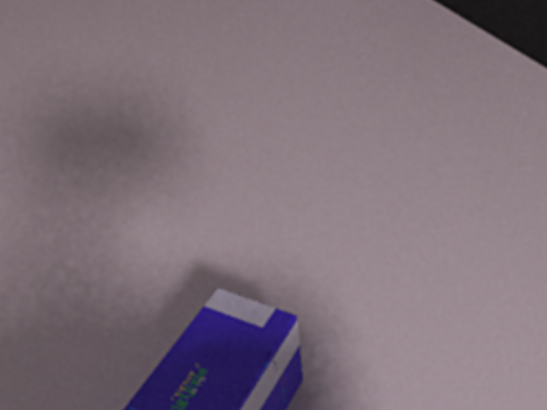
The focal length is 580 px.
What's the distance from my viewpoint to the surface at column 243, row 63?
41.3 cm
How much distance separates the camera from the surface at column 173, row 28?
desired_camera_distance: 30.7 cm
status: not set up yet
46.7 cm
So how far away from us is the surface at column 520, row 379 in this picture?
20.4 cm
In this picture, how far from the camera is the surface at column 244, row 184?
30.9 cm
